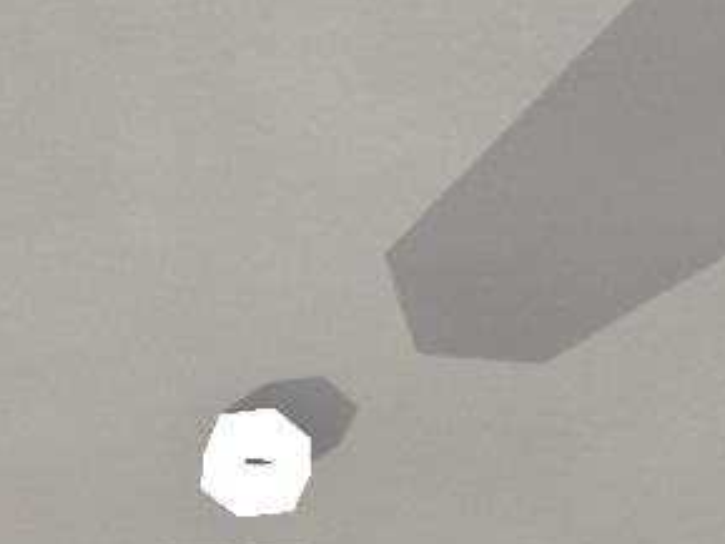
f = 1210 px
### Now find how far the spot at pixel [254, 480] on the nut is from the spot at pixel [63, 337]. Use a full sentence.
Measured point to point, the spot at pixel [254, 480] on the nut and the spot at pixel [63, 337] are 2.5 cm apart.

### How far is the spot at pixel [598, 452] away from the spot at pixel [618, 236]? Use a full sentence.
The distance from the spot at pixel [598, 452] to the spot at pixel [618, 236] is 2.7 cm.

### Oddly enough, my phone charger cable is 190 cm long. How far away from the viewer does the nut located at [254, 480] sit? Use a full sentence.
The distance between the lens and the nut located at [254, 480] is 12.7 cm.

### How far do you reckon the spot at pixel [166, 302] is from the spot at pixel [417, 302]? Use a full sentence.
The 3D distance between the spot at pixel [166, 302] and the spot at pixel [417, 302] comes to 2.4 cm.

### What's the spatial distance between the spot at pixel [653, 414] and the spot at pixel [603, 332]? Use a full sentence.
The 3D distance between the spot at pixel [653, 414] and the spot at pixel [603, 332] comes to 1.2 cm.

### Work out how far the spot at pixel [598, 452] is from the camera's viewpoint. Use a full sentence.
The spot at pixel [598, 452] is at a depth of 12.8 cm.

